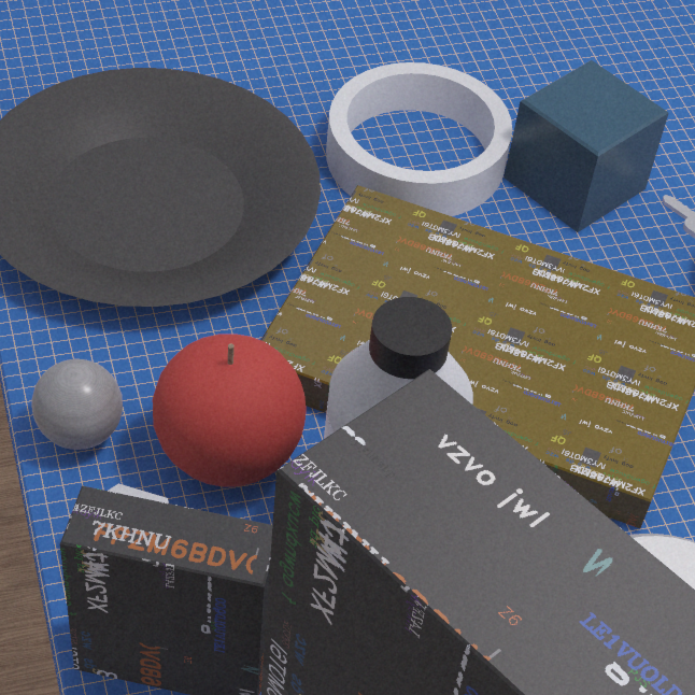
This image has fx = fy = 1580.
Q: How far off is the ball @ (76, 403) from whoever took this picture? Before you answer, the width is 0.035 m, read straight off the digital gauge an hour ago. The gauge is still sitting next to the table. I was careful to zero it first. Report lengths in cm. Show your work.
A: Real span ≈ 3.5 cm, as given
Opposite edges: (32, 404), (122, 404)
Span in the image = 122 − 32 = 90 px
Depth = focal length × real span / span in the image = 1580 × 3.5 / 90 = 61.4 cm
